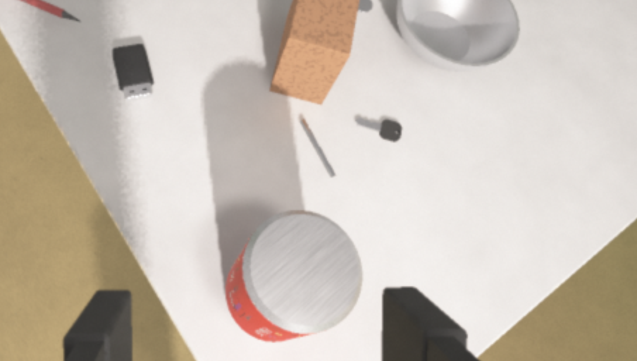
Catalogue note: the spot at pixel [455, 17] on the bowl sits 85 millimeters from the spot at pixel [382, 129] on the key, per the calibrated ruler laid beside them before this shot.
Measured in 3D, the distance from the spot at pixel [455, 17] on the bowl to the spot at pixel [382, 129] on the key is 85 millimeters.
